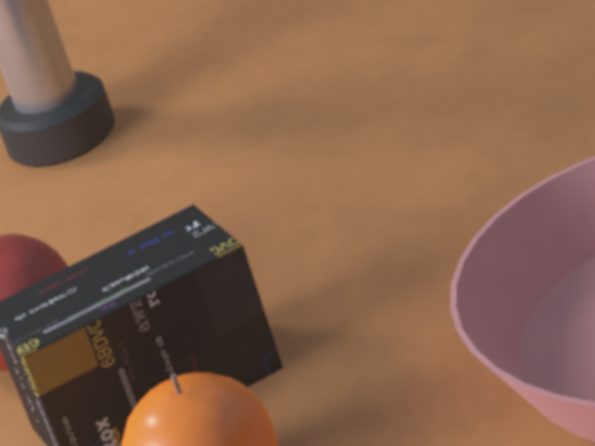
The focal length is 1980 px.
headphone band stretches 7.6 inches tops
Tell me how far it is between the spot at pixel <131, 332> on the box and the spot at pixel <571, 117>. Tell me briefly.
~13.5 inches
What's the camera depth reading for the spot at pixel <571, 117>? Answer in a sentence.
The camera is 47.8 inches from the spot at pixel <571, 117>.
